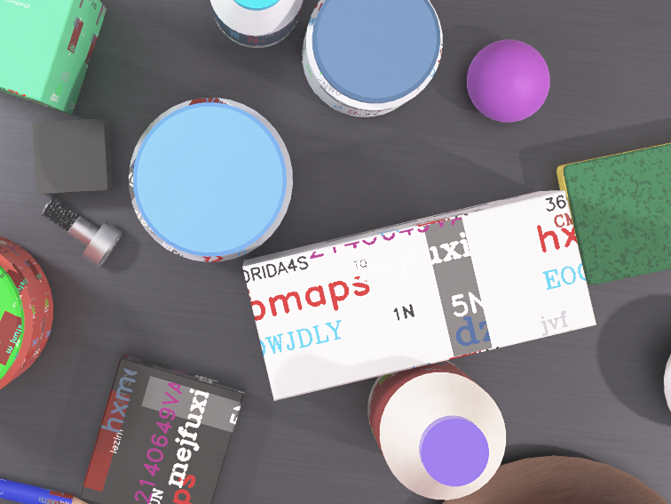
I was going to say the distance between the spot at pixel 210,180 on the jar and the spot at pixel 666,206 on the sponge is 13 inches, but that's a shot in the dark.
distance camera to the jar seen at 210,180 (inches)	37.4
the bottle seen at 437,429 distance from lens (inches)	34.7
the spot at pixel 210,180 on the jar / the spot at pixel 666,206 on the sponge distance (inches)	9.6
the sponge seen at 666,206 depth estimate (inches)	40.6
